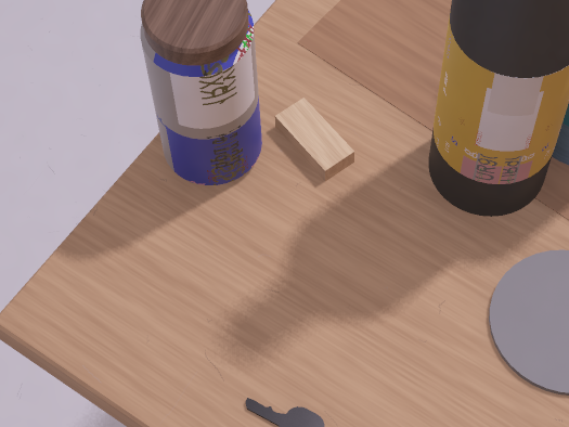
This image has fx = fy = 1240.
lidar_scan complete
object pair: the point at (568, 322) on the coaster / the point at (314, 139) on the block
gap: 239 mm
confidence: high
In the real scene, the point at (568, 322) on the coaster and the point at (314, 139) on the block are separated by 239 mm, point to point.
